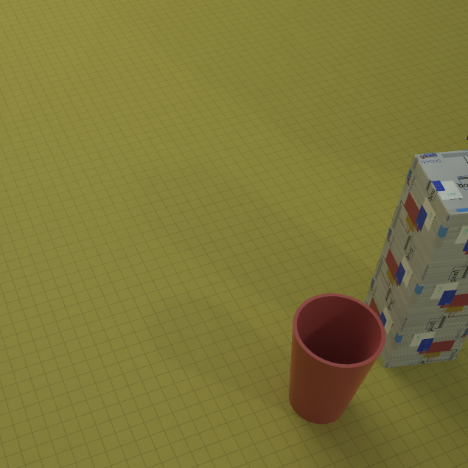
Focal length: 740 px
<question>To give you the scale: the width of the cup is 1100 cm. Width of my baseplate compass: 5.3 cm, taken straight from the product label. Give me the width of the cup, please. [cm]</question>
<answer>It looks closer to 6.3 cm, so I'd double-check that 1100 cm.</answer>
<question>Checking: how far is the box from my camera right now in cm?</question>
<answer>54.8 cm</answer>
